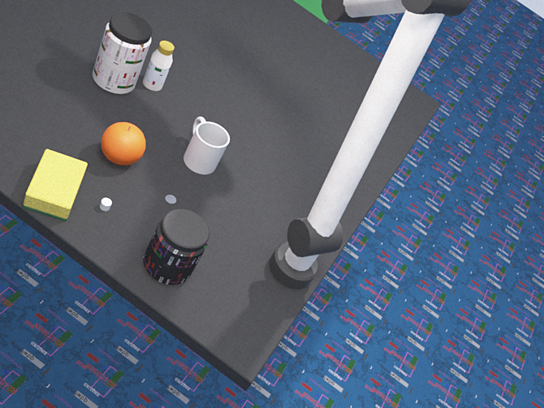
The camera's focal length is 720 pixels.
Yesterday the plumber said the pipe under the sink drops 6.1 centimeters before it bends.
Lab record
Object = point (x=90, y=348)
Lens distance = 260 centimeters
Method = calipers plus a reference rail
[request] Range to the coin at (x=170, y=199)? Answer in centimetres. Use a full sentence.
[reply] The range from the camera to the coin at (x=170, y=199) is 164.9 cm.
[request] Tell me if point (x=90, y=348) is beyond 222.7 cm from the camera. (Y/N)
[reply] Y
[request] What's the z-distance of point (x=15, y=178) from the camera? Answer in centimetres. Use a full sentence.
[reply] In camera coordinates, point (x=15, y=178) has a depth of 151.4 cm.
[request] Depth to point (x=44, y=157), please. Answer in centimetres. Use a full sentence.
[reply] Relative to the camera, point (x=44, y=157) sits at a depth of 152.1 cm.
